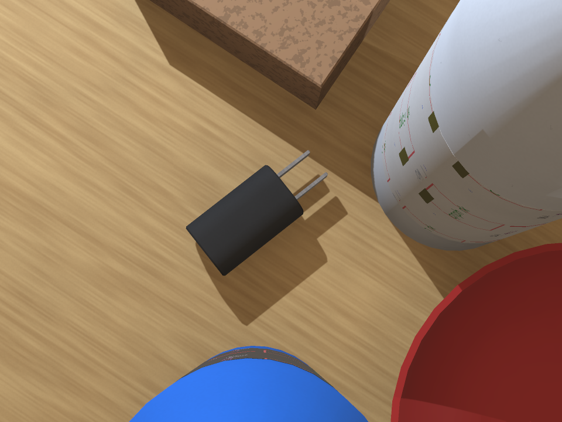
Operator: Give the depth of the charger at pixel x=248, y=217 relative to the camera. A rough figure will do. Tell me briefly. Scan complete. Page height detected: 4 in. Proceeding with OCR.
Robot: Roughly 16 in.
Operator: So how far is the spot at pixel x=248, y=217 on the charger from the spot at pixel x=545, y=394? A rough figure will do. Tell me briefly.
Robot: My estimate is 6 in.
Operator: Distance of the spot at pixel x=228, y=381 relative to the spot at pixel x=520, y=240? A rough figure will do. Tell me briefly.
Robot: Roughly 9 in.
